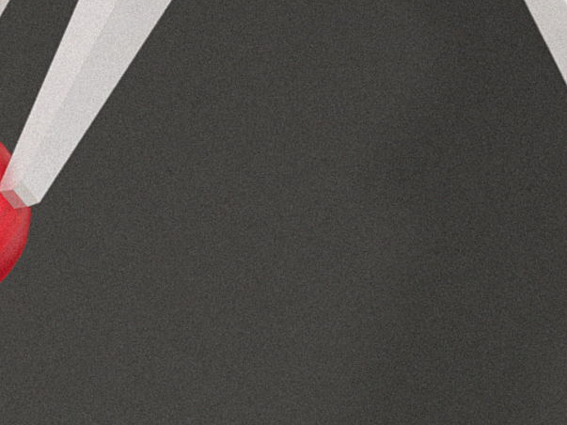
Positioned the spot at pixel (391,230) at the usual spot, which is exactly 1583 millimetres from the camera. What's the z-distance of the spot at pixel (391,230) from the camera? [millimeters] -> 1583 millimetres
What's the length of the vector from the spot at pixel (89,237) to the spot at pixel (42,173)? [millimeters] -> 932 millimetres
